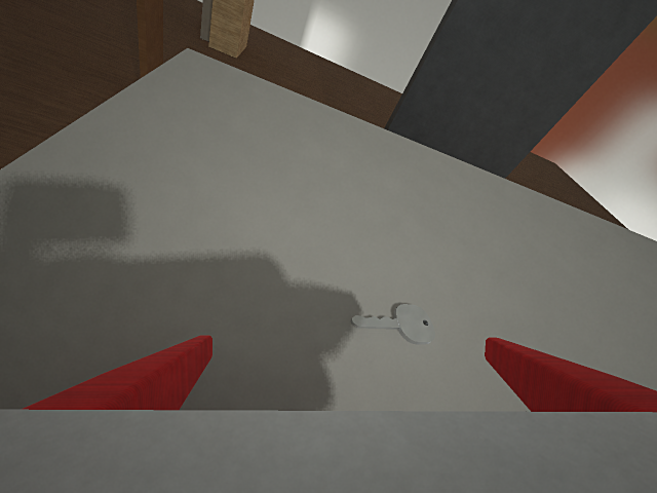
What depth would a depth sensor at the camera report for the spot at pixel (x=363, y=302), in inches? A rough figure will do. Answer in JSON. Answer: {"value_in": 7}
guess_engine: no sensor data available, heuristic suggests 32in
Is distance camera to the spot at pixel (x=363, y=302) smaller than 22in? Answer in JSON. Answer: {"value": true}
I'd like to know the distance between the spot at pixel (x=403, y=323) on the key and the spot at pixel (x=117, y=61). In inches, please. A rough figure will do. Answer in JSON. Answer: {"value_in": 97}
